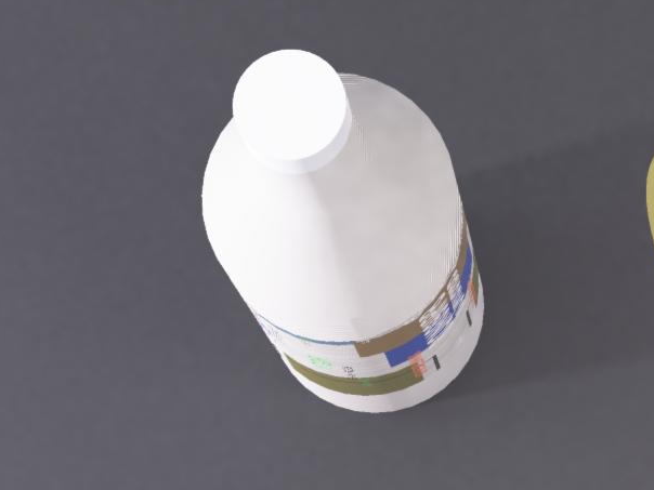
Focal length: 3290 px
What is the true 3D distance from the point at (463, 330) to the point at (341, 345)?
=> 0.1 meters
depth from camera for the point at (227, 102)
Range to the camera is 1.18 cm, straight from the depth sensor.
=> I think there's been a mix-up: it looks like 1.18 meters, not 1.18 cm.
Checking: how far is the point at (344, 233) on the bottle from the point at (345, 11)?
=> 0.26 meters
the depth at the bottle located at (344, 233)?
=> 0.94 meters
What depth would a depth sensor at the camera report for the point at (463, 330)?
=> 1.11 meters
